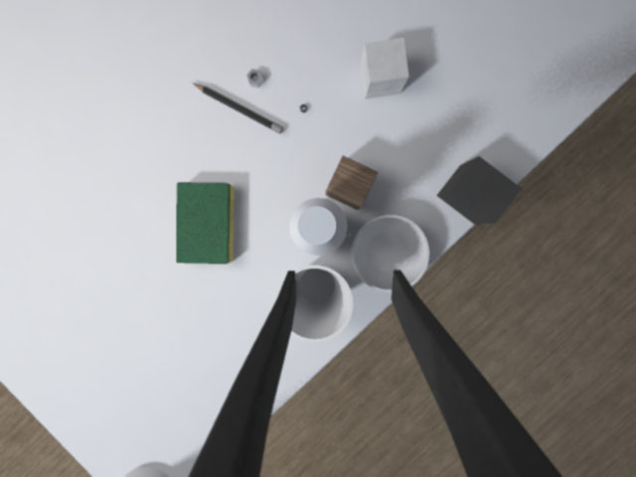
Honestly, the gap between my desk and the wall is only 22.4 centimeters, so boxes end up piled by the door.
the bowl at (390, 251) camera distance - 41 centimeters
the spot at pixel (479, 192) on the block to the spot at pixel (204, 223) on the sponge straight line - 33.7 centimeters
